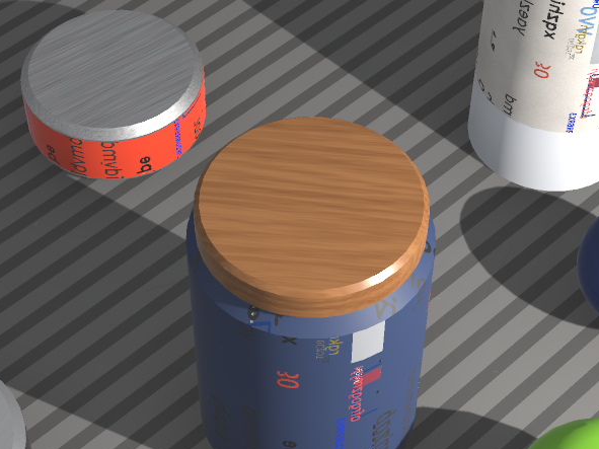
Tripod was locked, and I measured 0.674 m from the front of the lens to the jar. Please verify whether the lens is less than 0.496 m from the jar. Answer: No
